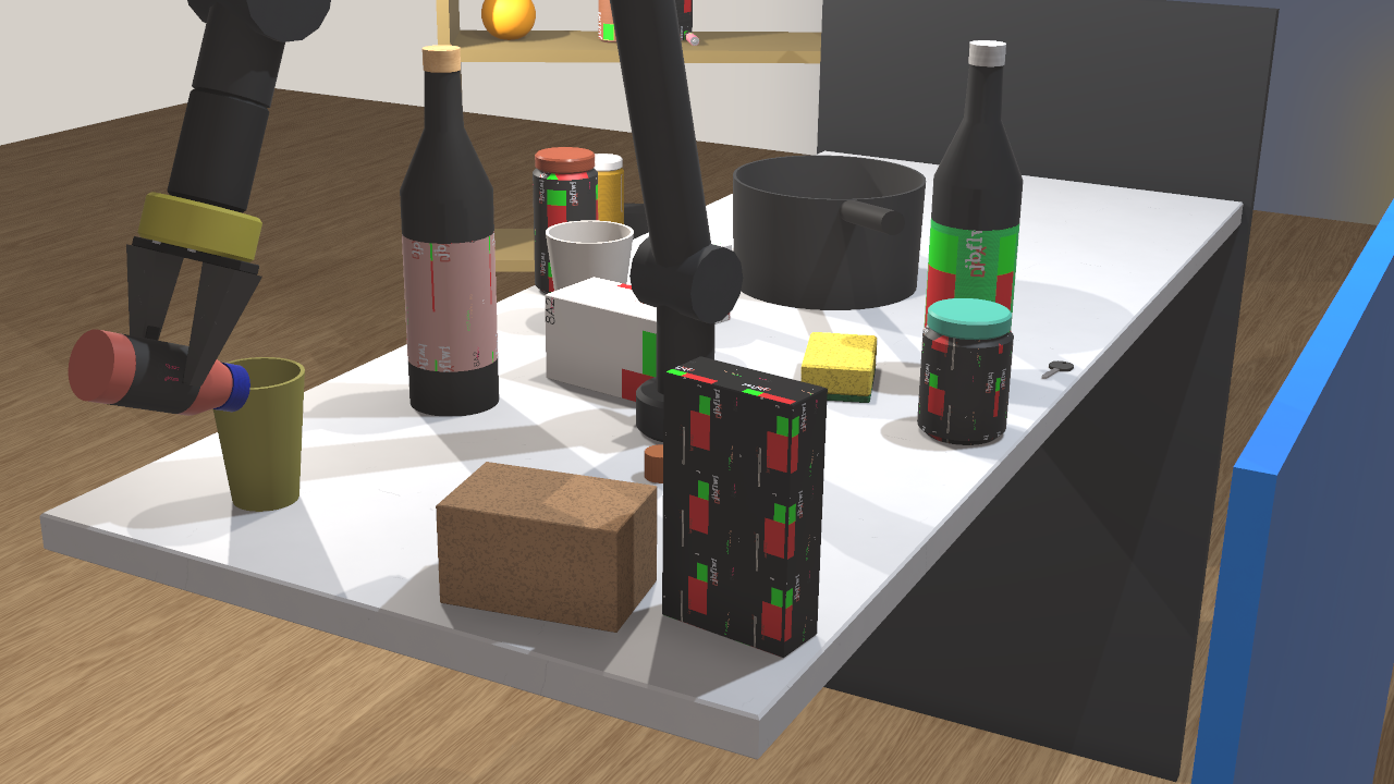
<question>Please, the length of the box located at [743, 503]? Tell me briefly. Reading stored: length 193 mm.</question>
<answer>That's given as 193 mm.</answer>
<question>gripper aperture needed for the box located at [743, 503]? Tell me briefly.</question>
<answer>114 mm</answer>
